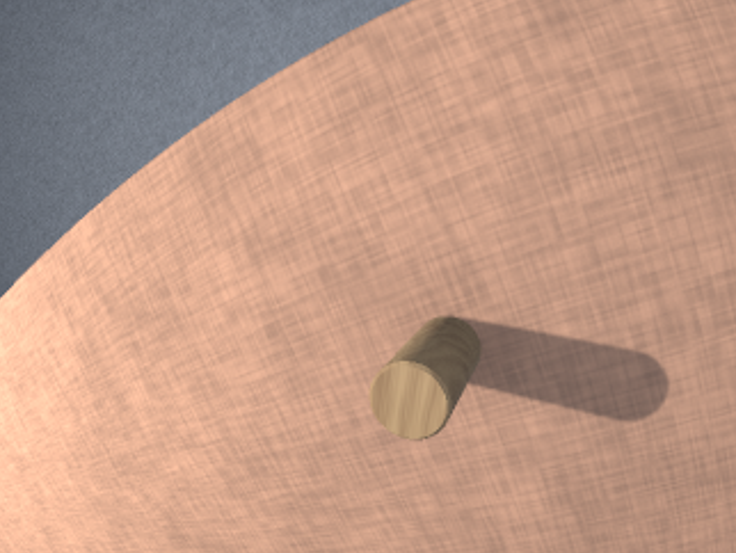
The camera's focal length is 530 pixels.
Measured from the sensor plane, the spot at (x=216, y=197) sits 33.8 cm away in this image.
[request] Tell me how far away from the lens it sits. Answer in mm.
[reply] 338 mm
